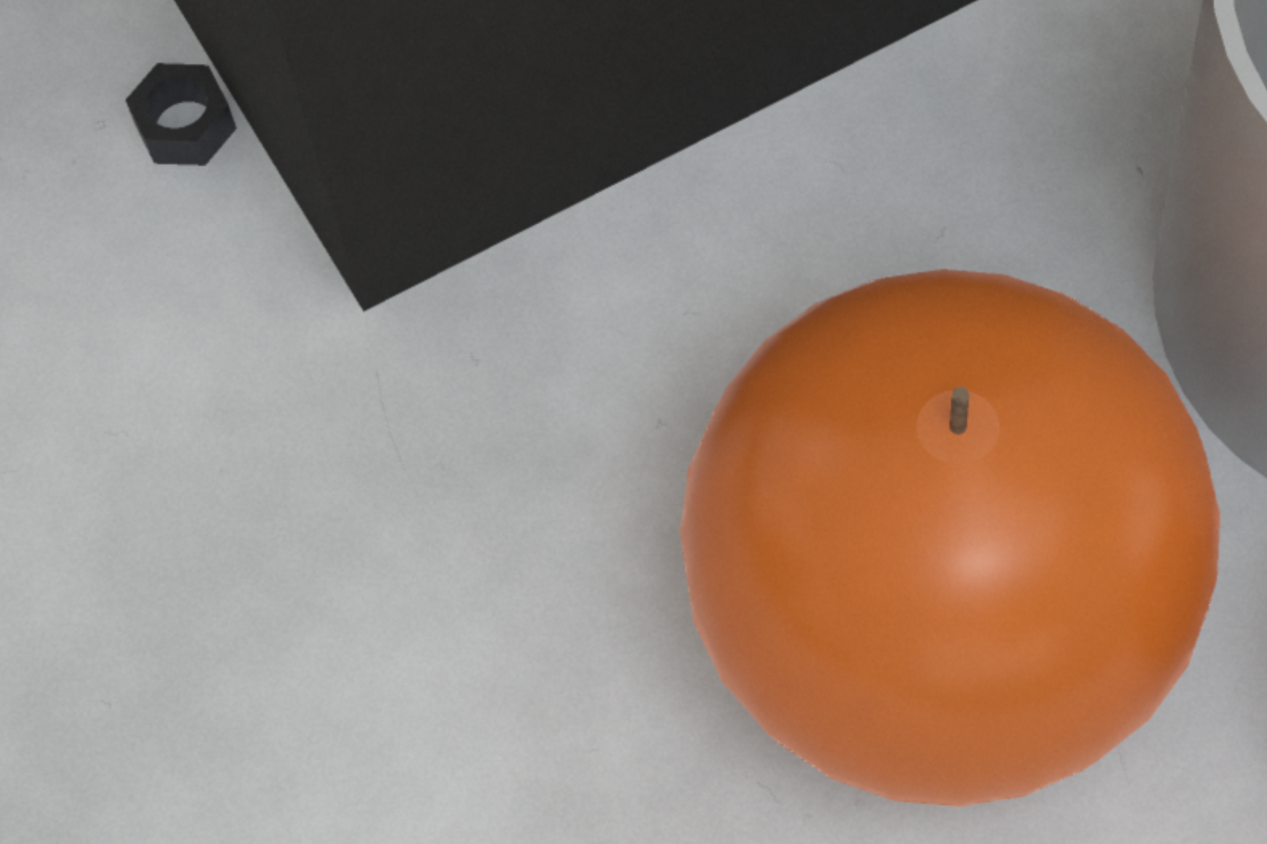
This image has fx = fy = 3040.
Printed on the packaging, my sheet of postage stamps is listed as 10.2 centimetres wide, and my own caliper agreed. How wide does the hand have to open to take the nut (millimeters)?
around 16 millimeters
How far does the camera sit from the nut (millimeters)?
around 547 millimeters
